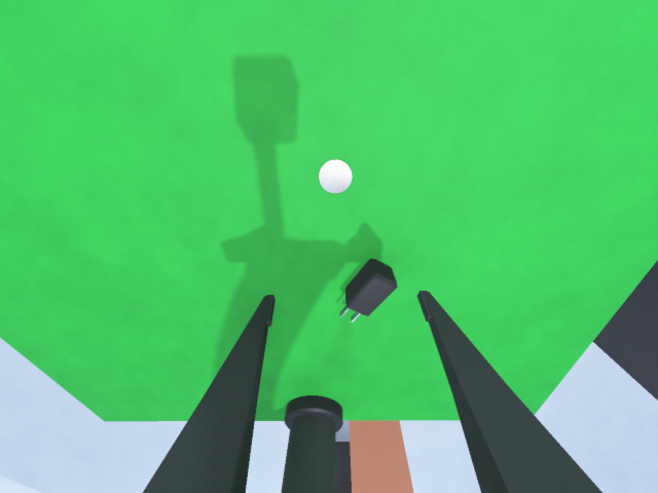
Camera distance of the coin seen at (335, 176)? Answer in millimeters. 173mm
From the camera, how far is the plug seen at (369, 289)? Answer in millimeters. 195mm
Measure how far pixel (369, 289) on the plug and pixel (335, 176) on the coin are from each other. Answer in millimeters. 97mm
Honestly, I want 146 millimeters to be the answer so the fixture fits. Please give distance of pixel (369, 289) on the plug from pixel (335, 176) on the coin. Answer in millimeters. 97mm
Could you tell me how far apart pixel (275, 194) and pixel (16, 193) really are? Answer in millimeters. 215mm
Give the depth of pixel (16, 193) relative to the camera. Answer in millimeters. 190mm
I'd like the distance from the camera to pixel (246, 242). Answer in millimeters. 208mm
